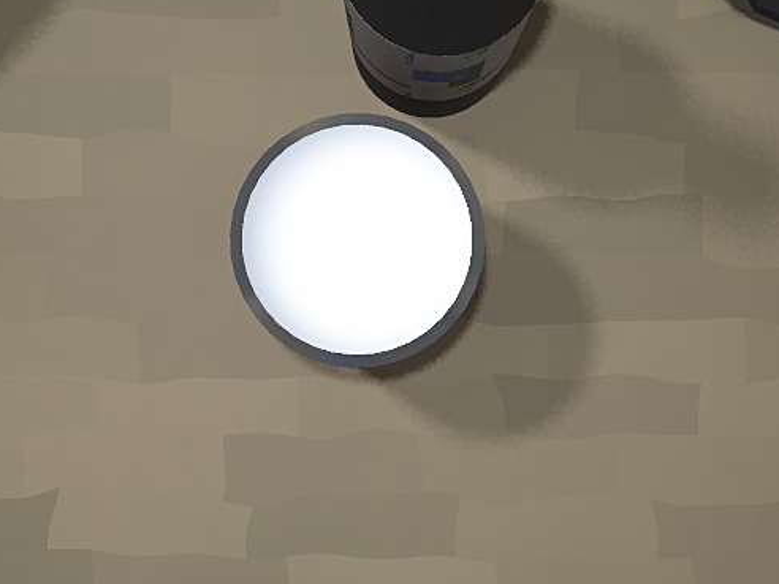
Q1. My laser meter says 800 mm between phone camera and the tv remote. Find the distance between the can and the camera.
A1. 334 mm

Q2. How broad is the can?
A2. 73 mm

